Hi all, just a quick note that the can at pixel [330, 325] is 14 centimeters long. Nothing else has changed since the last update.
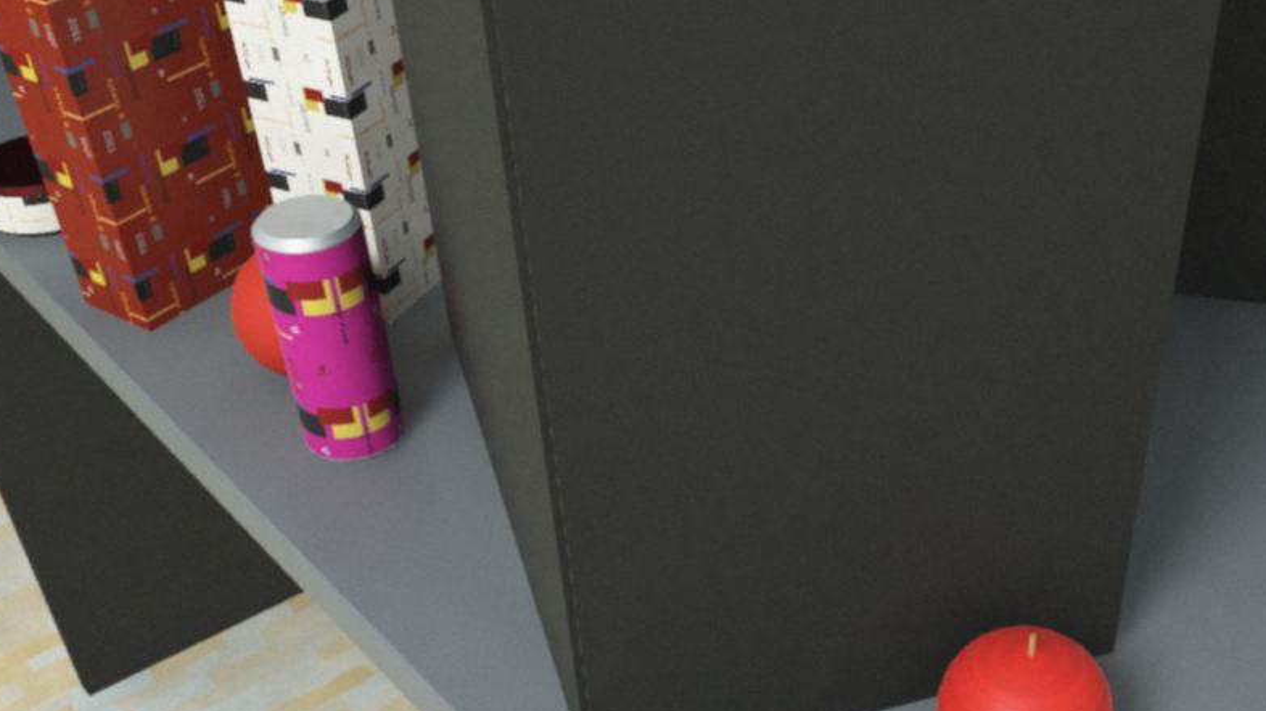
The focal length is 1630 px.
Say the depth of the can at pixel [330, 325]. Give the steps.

Actual span ~ 14.0 cm (as stated)
Edges: (299, 197), (365, 459)
Span in pixels = sqrt((365 - 299)**2 + (459 - 197)**2) = 270 px
Depth = focal length * actual span / span in pixels = 1630 * 14.0 / 270 = 84.5 cm
